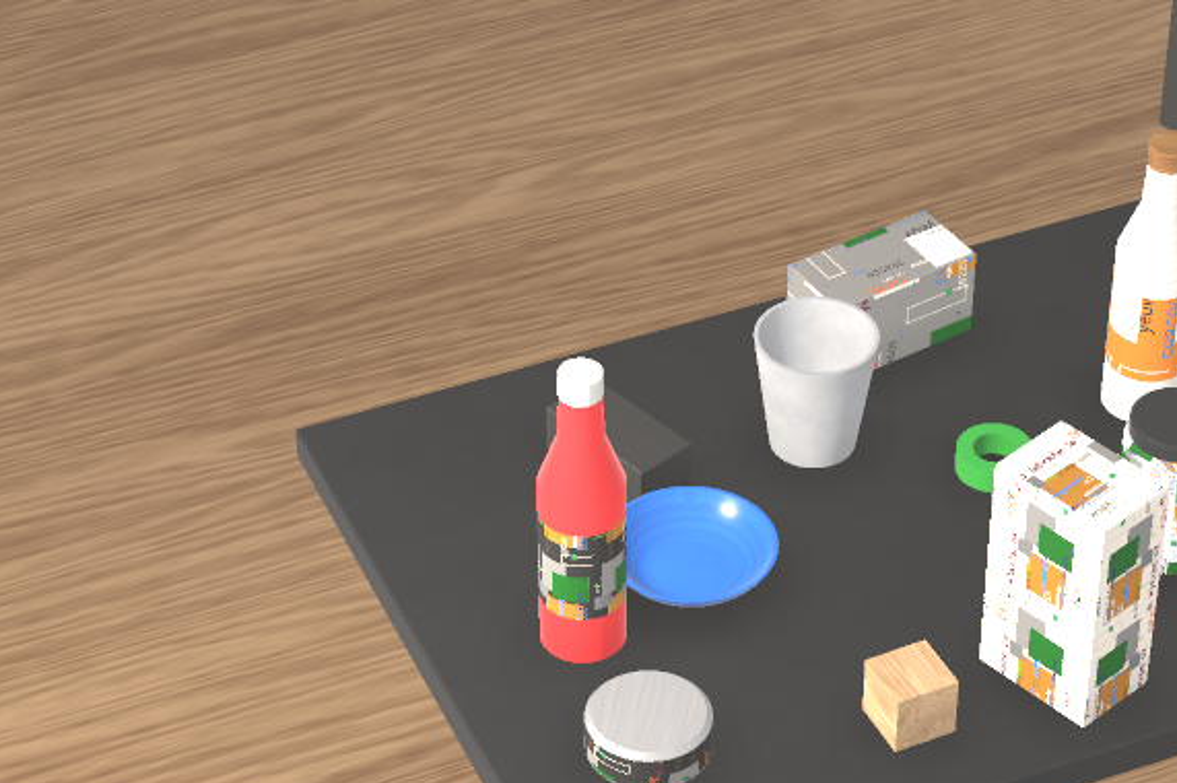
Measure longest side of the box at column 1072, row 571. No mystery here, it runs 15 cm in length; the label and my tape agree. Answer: 15 cm.
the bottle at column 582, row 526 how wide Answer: 5 cm wide.
